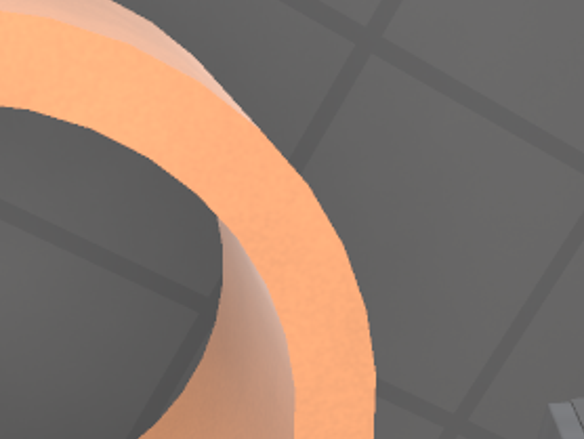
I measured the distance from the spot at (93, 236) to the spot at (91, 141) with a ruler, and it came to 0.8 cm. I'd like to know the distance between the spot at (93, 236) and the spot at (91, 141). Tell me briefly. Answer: That's given as 0.8 cm.
